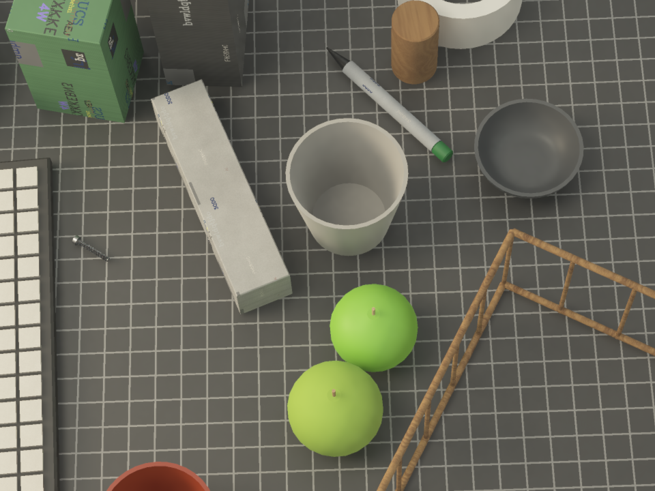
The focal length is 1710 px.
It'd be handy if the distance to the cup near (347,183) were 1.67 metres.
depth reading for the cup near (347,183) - 1.33 metres
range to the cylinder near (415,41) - 1.3 metres
